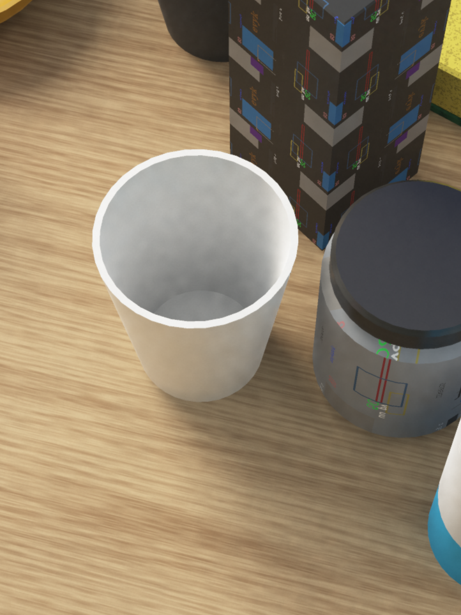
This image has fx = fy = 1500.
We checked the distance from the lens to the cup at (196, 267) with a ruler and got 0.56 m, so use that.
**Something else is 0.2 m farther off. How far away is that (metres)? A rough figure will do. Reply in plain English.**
That comes to 0.76 m.

